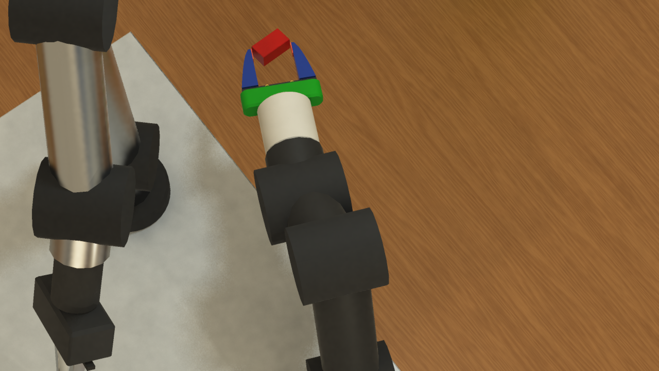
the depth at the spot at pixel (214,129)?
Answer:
342 cm from the camera.
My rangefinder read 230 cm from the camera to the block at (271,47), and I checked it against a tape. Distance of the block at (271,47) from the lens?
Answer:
It's 230 cm.
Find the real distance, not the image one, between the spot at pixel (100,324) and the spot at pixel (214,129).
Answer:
Straight line: 145 cm.
